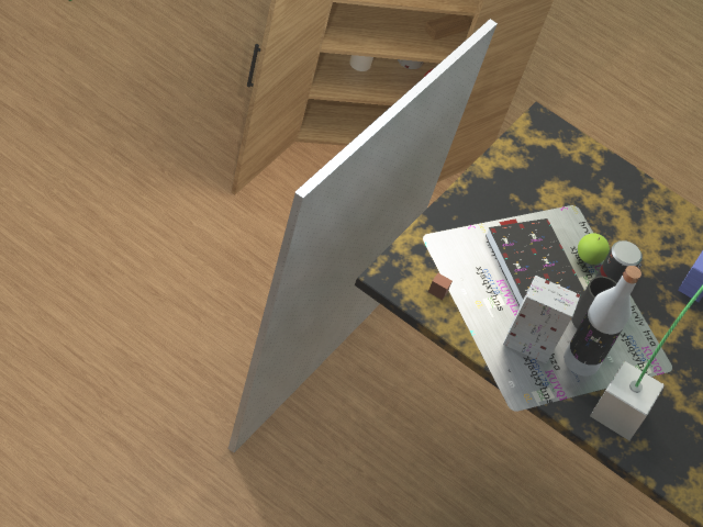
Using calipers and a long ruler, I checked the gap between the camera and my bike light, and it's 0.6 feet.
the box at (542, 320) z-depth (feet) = 9.2
